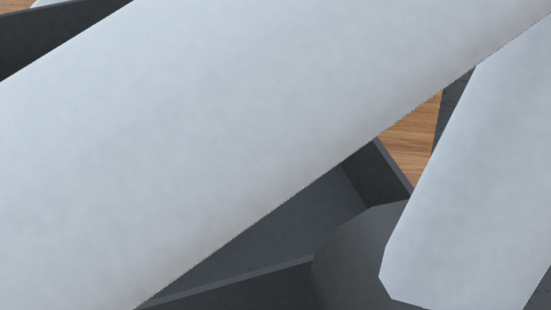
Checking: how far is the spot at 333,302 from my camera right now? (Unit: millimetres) Close to 455 millimetres.
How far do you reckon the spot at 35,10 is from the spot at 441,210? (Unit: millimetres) I get 539 millimetres.
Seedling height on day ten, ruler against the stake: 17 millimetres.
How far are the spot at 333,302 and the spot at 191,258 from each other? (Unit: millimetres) roughly 218 millimetres
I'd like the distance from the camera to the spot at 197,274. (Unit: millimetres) Maybe 650 millimetres.
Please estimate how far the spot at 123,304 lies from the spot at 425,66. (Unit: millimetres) I'd say 105 millimetres.
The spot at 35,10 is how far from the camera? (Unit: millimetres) Maybe 831 millimetres.
